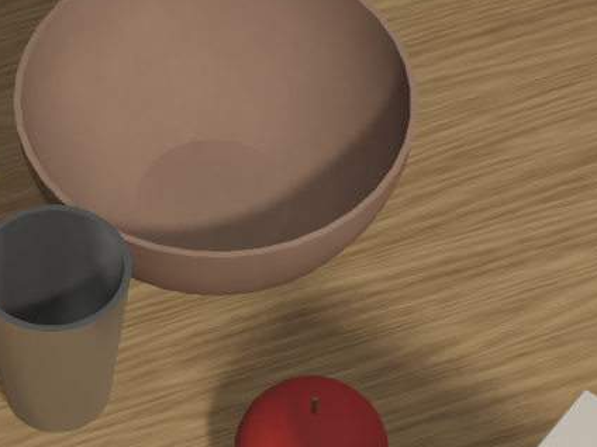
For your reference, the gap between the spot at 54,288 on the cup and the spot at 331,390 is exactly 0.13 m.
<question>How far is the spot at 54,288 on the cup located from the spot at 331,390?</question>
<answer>0.13 m</answer>
